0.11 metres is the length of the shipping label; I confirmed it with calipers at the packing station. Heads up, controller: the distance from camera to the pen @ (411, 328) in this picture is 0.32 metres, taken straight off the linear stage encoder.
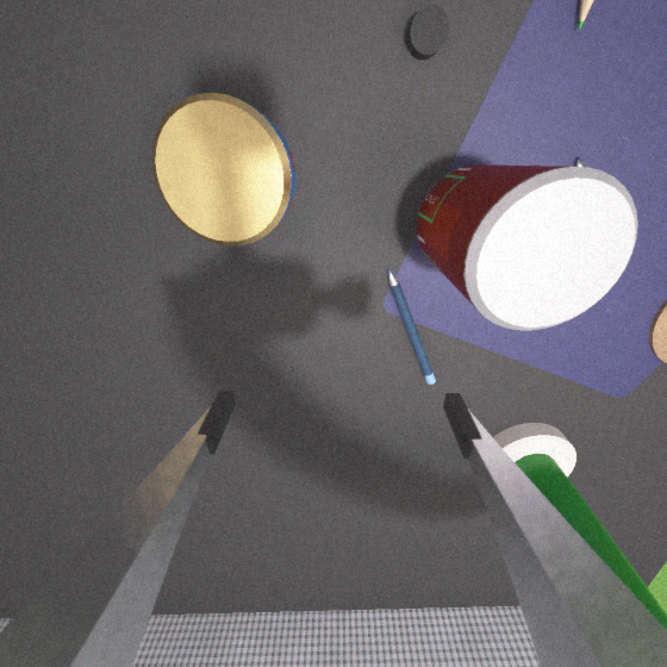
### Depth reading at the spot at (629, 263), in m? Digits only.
0.298

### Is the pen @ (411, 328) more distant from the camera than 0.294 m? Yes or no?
yes

